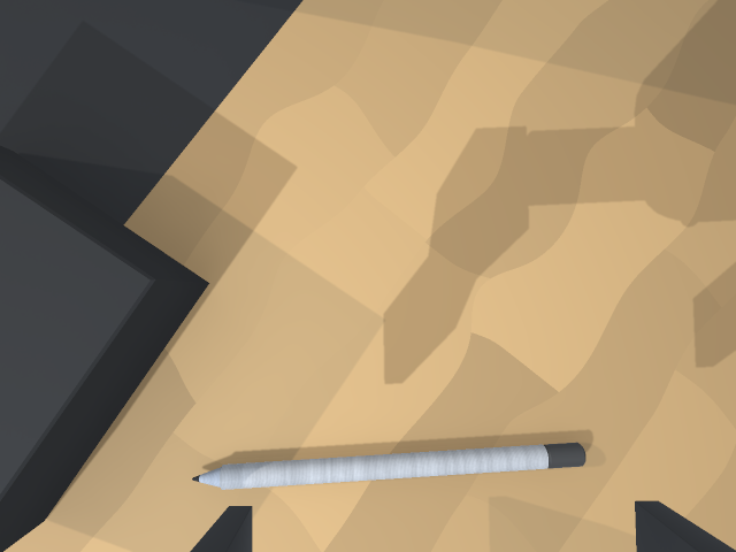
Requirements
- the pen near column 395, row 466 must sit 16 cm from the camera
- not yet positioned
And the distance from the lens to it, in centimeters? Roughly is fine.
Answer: 17
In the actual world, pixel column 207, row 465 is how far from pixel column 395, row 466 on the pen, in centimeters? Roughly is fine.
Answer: 7
